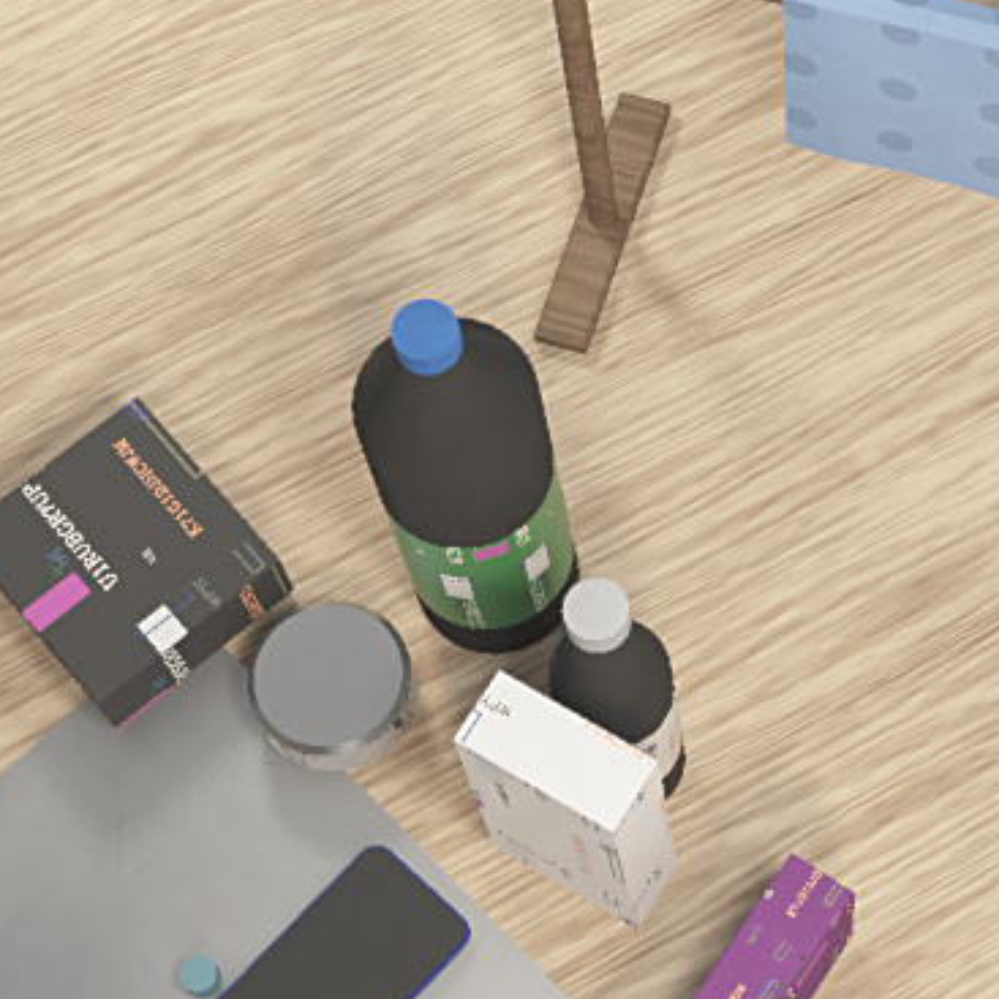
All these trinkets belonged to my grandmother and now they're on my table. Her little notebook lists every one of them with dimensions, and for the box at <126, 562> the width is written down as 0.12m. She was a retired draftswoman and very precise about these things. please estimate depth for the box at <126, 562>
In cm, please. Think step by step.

Real size: about 12.0 cm (as stated)
Edge pixels: (36, 631), (217, 488)
Size in pixels = sqrt((217 - 36)^2 + (631 - 488)^2) = 231 px
Focal length: about 3000 px
Depth = focal length * real size / size in pixels = 3000 * 12.0 / 231 = 155.8 cm
